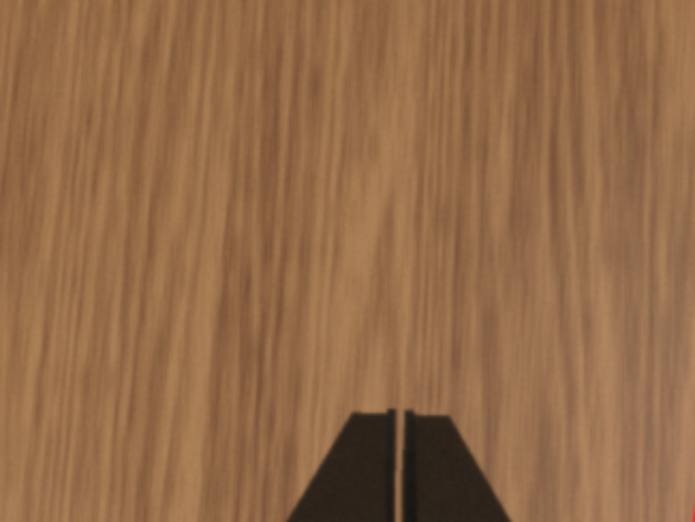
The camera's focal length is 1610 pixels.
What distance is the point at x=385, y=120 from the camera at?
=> approximately 30.2 centimeters
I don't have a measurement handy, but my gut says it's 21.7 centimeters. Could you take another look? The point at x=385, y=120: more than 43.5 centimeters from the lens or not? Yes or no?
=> no
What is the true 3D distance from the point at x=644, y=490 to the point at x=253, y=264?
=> approximately 8.4 centimeters
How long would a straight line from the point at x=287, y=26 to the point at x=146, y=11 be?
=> approximately 3 centimeters
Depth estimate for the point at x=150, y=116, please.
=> approximately 31.6 centimeters
